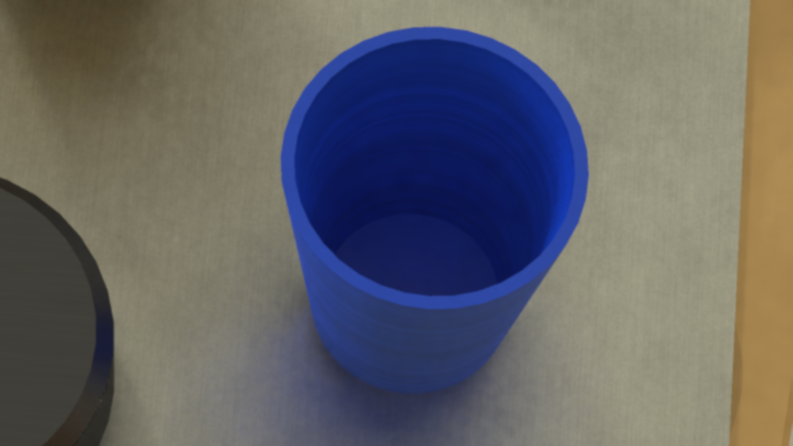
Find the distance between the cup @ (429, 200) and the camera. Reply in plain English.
The z-distance from the camera to the cup @ (429, 200) is 926 millimeters.
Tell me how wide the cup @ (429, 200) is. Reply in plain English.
The span of the cup @ (429, 200) from edge to edge is 66 millimeters.
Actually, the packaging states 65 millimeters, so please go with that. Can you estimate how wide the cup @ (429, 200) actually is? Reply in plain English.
The width across the cup @ (429, 200) works out to 65 millimeters.
